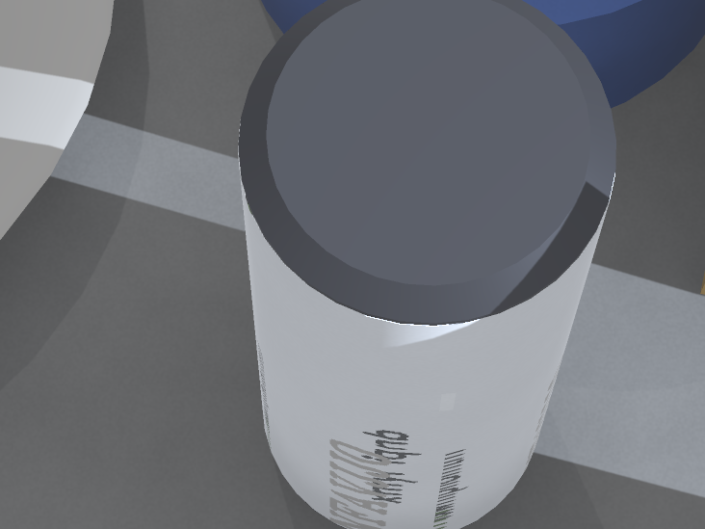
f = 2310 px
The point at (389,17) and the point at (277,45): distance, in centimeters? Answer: 1.6 centimetres.
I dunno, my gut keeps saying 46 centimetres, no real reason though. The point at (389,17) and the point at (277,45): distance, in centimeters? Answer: 1.6 centimetres.
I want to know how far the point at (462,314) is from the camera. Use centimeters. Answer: 31.4 centimetres.
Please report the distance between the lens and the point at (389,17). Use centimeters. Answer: 32.6 centimetres.
